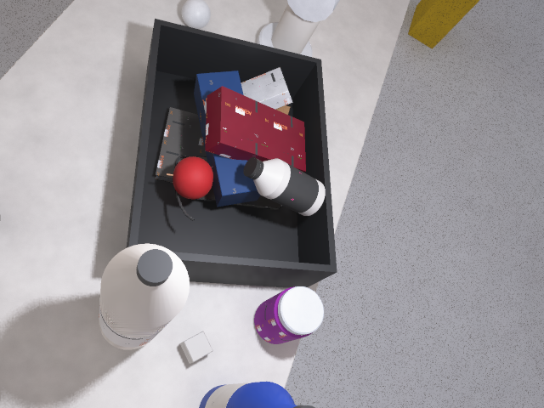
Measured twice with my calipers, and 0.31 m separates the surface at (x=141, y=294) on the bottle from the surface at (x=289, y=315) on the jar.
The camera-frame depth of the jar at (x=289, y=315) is 0.73 m.
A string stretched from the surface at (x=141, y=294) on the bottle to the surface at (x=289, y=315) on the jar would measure 0.31 m.
